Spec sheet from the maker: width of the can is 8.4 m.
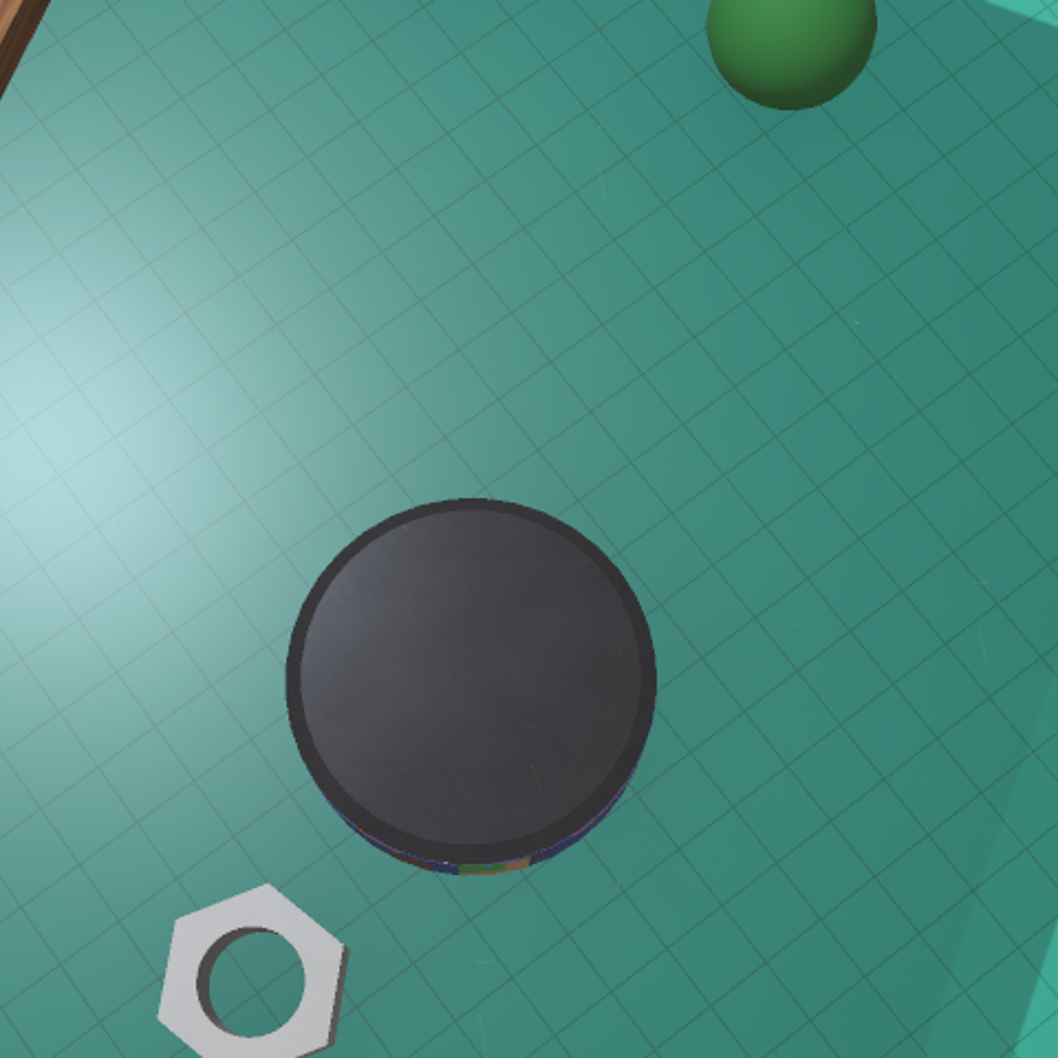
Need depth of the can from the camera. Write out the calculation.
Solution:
8.4 m can't be right, so I'll go by the picture.
True size ≈ 8.4 cm
Opposite edges: (285, 686), (655, 686)
Size in the image = 655 − 285 = 370 px
Focal length ≈ 2080 px
Depth = focal length × true size / size in the image = 2080 × 8.4 / 370 = 47.2 cm
